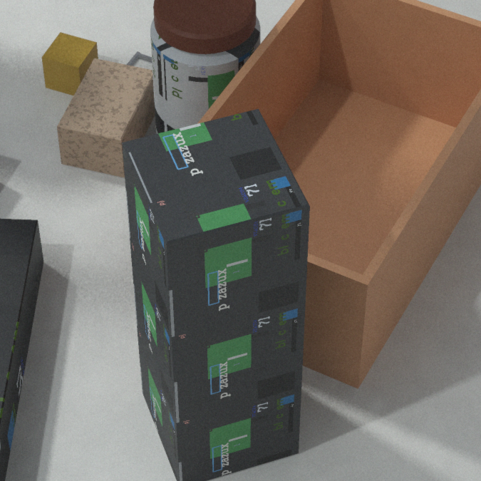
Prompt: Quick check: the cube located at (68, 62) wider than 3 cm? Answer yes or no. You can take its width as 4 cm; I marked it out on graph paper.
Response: yes

